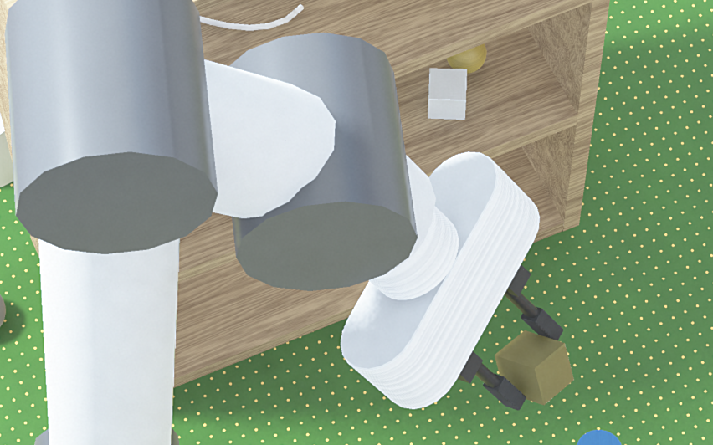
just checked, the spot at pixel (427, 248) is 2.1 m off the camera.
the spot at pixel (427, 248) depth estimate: 2.1 m
